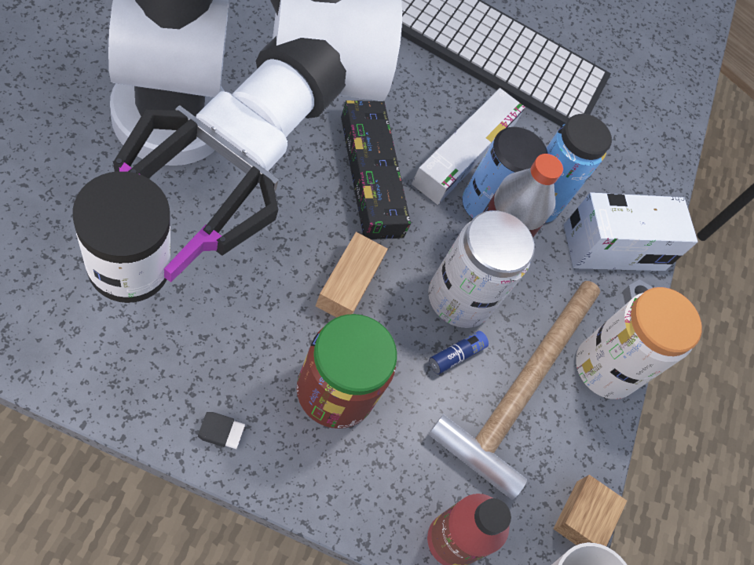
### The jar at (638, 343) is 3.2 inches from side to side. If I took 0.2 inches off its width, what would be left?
3 inches

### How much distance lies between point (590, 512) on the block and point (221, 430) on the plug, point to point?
Approximately 16 inches

